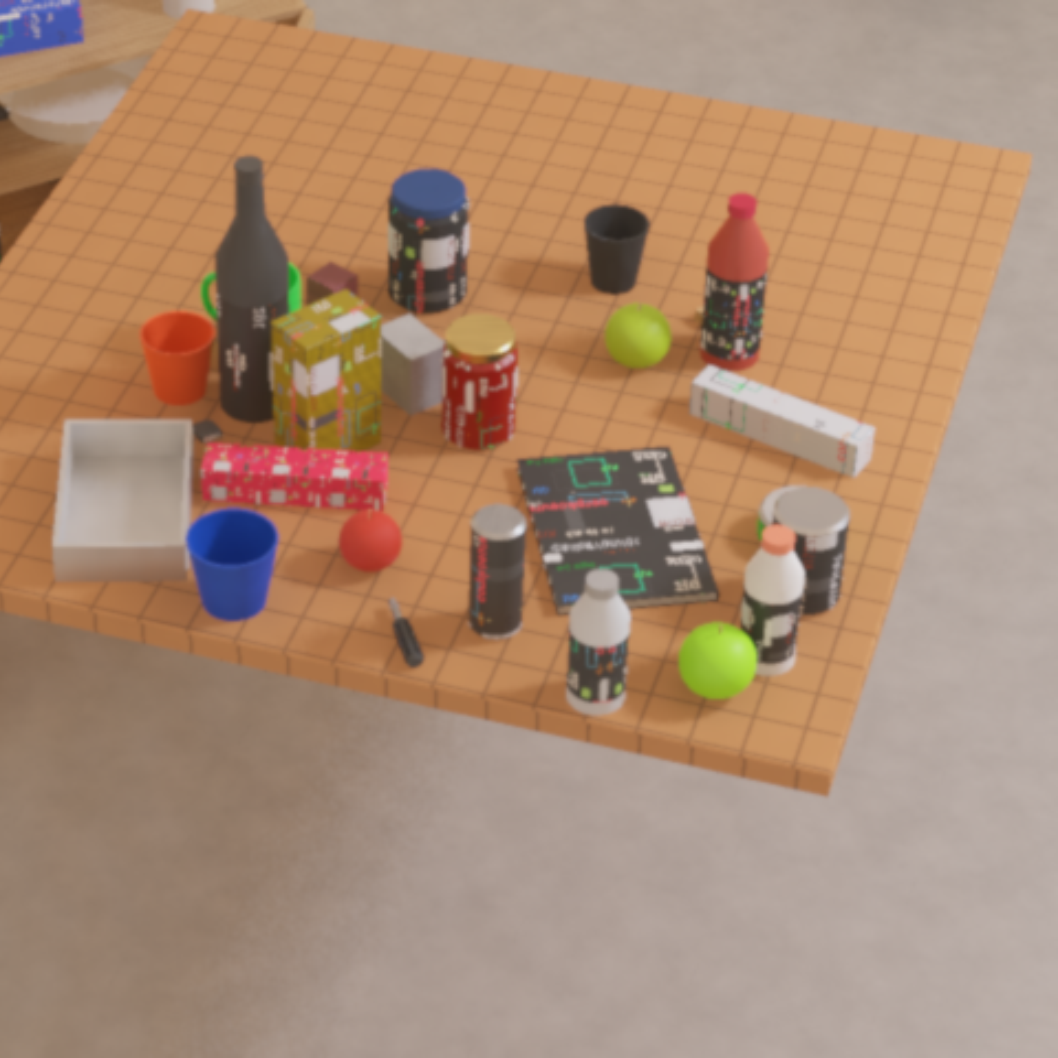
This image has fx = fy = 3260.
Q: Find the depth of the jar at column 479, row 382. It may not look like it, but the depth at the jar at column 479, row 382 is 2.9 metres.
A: 2.9 metres.
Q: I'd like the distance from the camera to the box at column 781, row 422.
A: 2.94 metres.
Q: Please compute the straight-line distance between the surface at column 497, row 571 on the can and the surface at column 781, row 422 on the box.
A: 0.38 metres.
